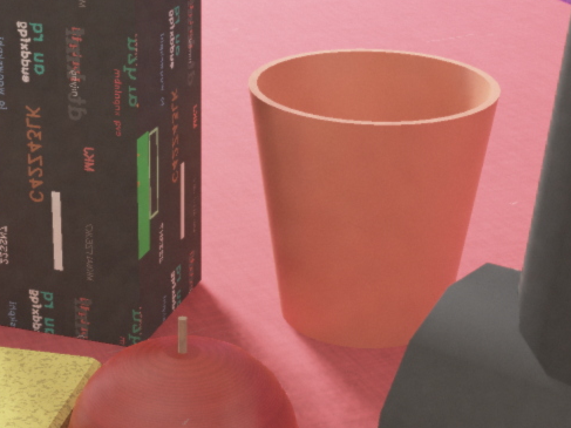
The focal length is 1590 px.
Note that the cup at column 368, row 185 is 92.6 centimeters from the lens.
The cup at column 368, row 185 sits 92.6 centimeters from the camera.
